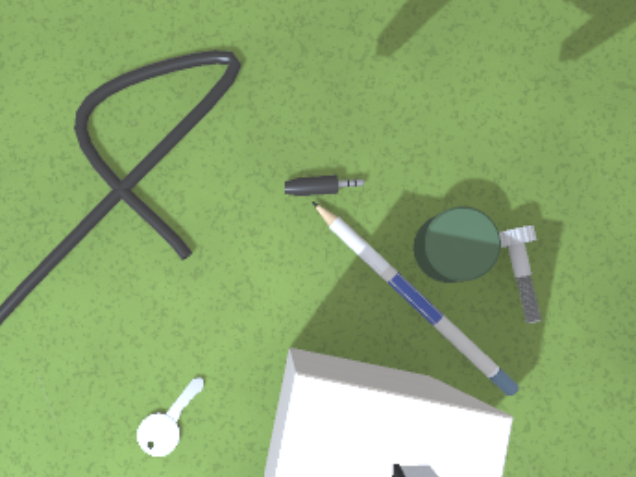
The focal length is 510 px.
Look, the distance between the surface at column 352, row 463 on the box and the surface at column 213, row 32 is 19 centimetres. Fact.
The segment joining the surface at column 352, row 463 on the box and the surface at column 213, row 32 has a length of 19 centimetres.
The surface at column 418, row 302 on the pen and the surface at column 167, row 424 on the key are 11.9 centimetres apart.
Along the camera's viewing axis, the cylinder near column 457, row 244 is 21.1 centimetres out.
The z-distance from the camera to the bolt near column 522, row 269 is 22 centimetres.
